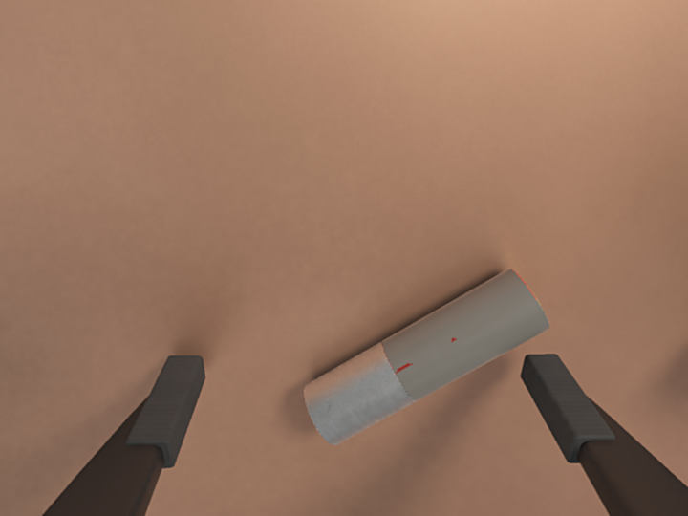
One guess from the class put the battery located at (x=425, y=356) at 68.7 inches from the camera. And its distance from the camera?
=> approximately 4.6 inches
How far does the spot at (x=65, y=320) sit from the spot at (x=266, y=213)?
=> approximately 2.3 inches
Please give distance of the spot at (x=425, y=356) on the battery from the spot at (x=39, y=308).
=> approximately 3.8 inches
